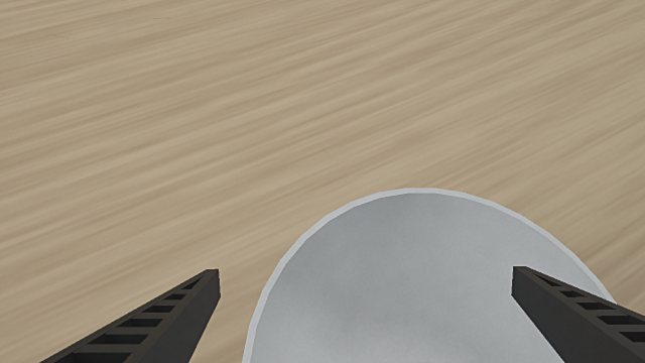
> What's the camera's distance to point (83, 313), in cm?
20.5
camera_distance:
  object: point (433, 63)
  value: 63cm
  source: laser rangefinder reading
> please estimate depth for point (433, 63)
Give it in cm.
63
